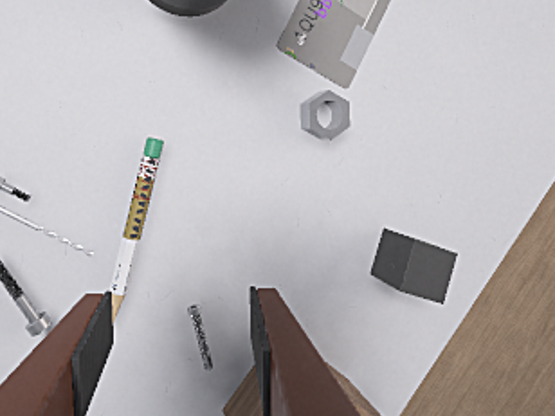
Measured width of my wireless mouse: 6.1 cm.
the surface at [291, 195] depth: 26.5 cm
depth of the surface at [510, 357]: 134.1 cm
